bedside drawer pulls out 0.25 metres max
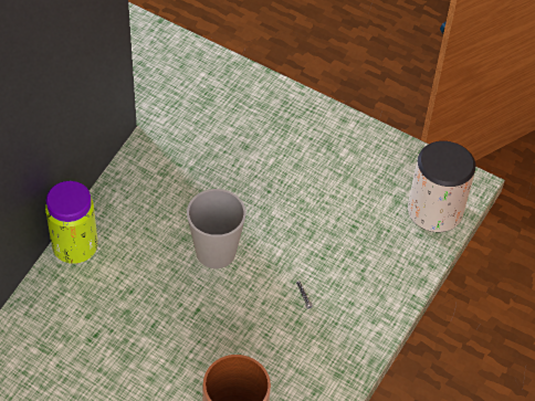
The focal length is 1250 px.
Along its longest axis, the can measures 0.12 metres.
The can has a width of 0.07 metres.
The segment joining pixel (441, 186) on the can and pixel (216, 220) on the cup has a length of 0.29 metres.
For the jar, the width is 0.06 metres.
